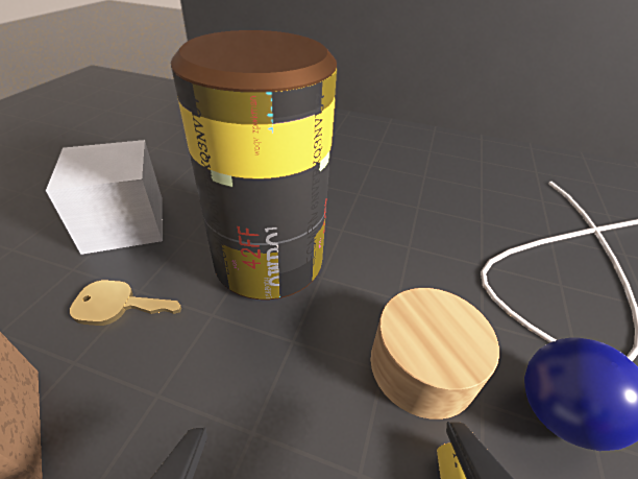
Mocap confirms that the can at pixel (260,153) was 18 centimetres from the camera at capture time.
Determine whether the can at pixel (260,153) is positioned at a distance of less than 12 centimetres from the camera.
No

